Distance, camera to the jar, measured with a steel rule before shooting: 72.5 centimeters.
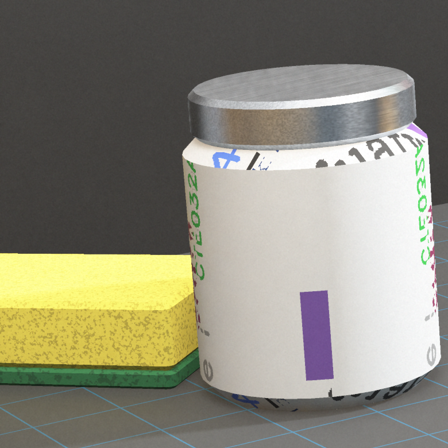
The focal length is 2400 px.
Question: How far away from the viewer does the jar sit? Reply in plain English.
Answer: The distance between the lens and the jar is 72.5 centimeters.

